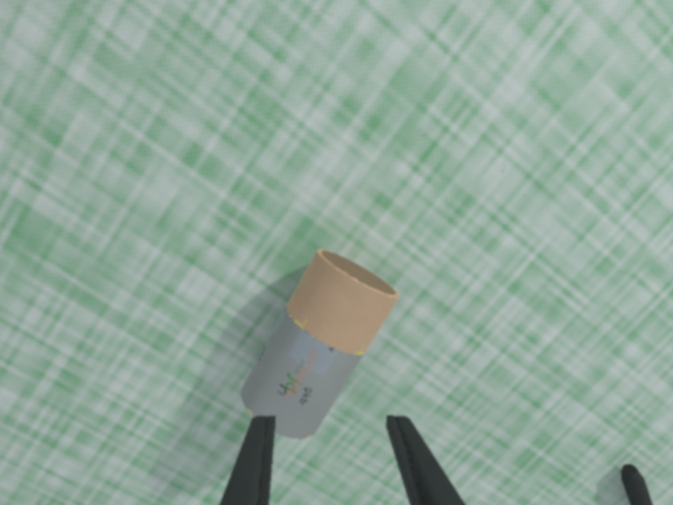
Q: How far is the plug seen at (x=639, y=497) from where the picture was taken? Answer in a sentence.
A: It's roughly 198 millimetres from the lens.
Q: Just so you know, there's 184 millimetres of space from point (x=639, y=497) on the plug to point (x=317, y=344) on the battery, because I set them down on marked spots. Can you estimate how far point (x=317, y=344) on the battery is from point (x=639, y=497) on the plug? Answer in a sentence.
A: You said it's 184 millimetres.
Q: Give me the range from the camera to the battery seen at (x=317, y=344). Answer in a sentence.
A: The depth is 140 millimetres.
